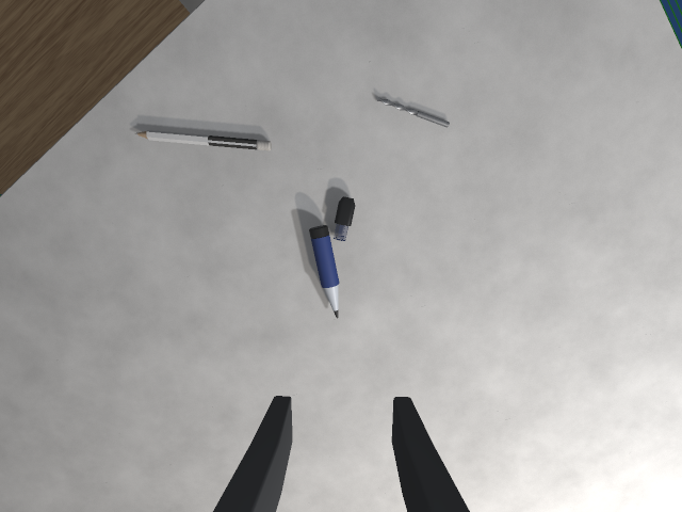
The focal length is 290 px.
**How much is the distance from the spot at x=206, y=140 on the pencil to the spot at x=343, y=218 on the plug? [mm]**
142 mm

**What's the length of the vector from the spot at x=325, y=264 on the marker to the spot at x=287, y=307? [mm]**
69 mm

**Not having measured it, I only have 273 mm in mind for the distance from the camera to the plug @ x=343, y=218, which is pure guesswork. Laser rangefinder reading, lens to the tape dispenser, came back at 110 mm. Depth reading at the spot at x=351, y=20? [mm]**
250 mm

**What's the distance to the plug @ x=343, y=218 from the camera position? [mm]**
274 mm

